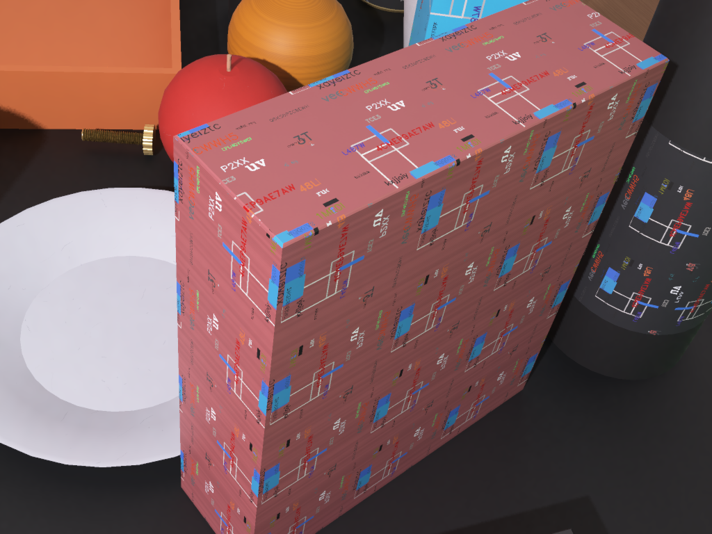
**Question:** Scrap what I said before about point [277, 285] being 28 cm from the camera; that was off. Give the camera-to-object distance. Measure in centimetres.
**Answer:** Roughly 26.4 cm

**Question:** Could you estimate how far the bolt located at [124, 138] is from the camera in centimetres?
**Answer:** Roughly 57.4 cm

